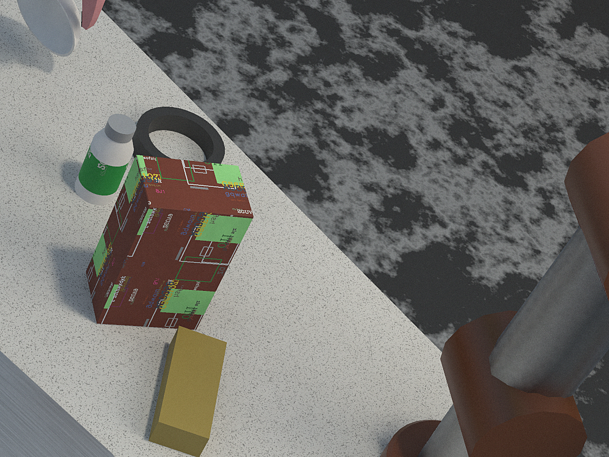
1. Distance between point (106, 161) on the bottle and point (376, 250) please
My estimate is 134 centimeters.
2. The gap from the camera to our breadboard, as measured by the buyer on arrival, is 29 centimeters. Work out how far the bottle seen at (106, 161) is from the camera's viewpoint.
Looks like 177 centimeters.
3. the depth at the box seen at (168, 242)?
It's roughly 164 centimeters from the lens.
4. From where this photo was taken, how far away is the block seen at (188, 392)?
It's roughly 164 centimeters from the lens.
